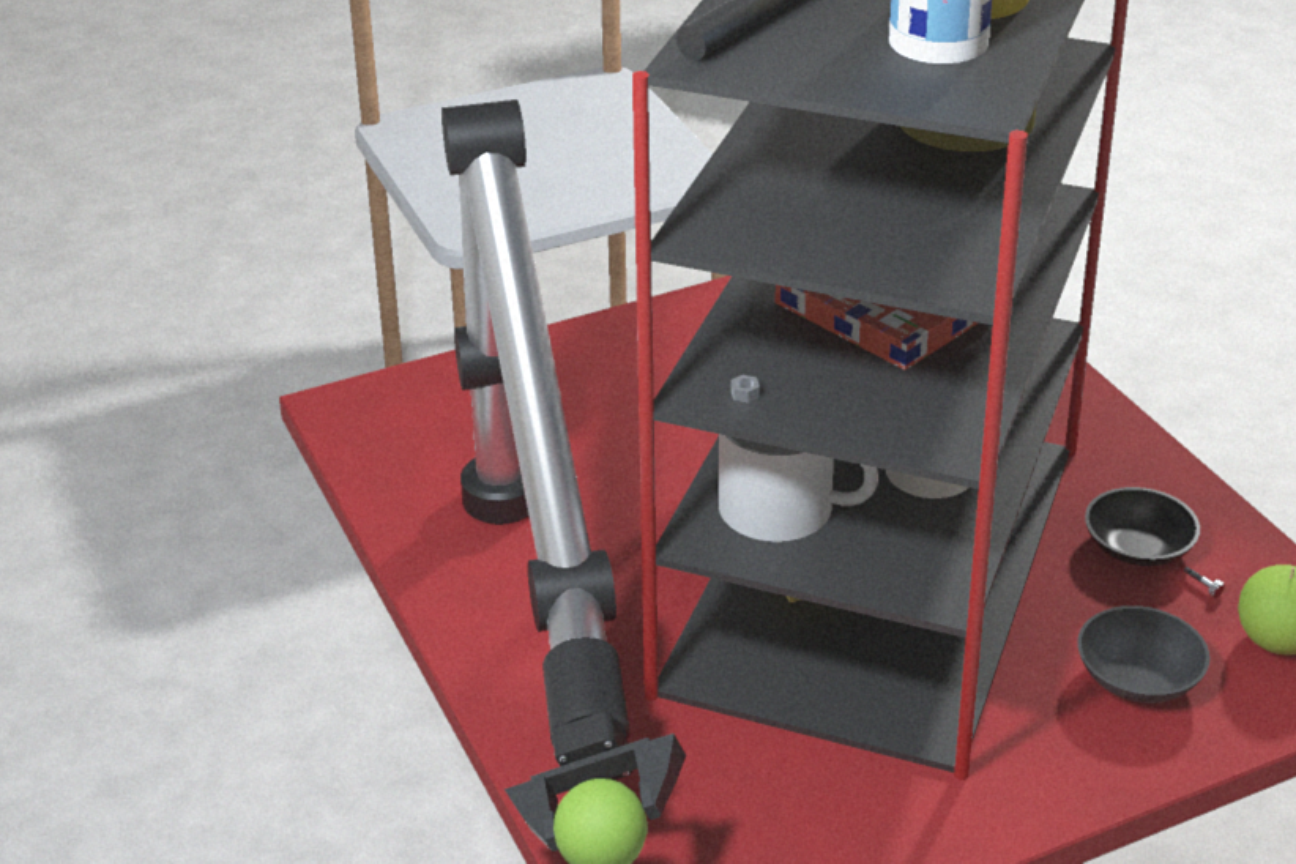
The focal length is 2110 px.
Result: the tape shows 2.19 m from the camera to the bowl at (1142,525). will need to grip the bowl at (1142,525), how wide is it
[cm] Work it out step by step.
Distance from the camera ~ 219.0 cm (as stated)
Opposite edges: (1087, 526), (1199, 526)
Span in pixels = 1199 - 1087 = 112 px
Actual span = distance from the camera * span in pixels / focal length = 219.0 * 112 / 2110 = 11.6 cm
